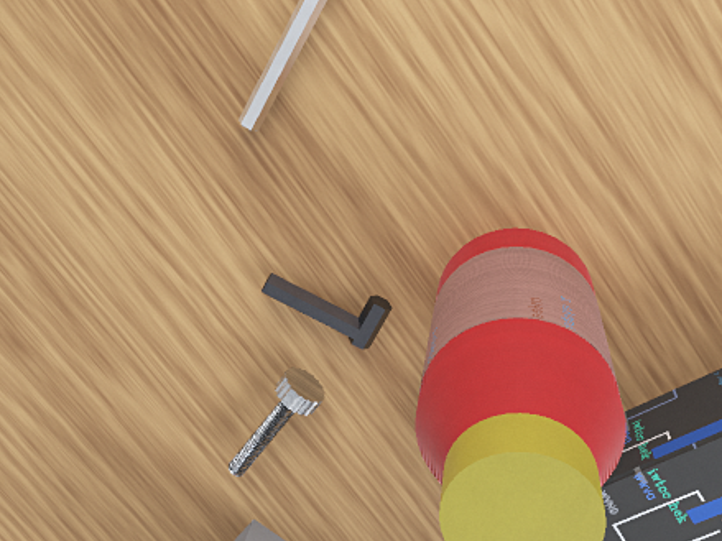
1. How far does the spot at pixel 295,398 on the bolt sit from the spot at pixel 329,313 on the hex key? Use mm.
28 mm
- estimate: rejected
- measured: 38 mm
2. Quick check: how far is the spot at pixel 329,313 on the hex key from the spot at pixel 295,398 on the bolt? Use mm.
38 mm
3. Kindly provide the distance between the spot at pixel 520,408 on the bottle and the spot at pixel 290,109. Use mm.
154 mm
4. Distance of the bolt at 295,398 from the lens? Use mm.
350 mm
